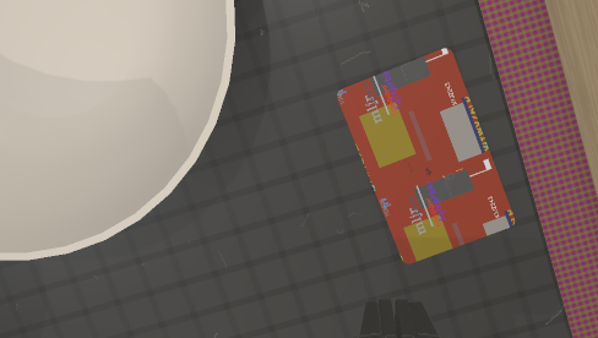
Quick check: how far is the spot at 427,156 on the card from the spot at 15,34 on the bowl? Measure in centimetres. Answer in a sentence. It comes to 19 centimeters.
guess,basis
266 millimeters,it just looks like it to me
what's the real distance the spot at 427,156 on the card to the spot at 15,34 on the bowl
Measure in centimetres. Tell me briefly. approx 19 centimeters
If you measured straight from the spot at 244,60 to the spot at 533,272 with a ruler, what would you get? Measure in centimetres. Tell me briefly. Just about 16.2 centimeters.
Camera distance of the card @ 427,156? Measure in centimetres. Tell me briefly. About 22.7 centimeters.
